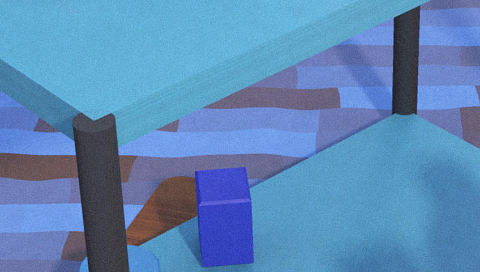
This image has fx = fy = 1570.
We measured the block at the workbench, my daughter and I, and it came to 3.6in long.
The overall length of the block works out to 3.6in.
